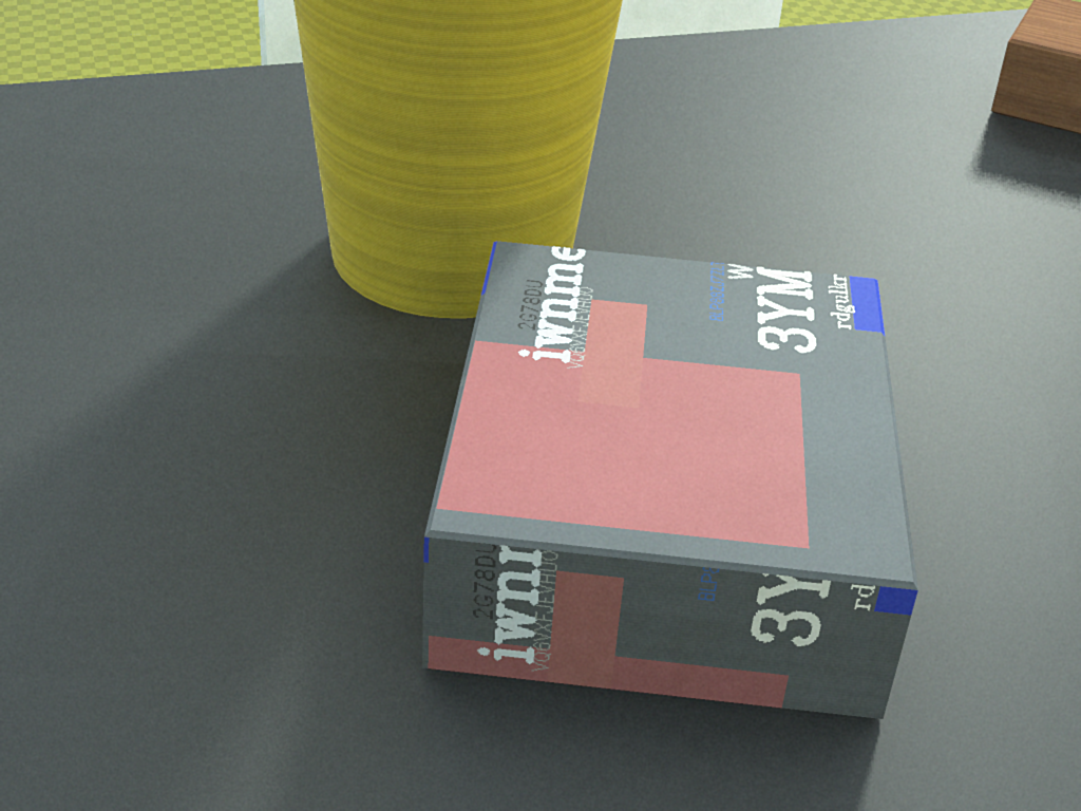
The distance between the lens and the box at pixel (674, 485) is 24cm.
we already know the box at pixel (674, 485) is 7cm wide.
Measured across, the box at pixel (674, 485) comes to 7cm.
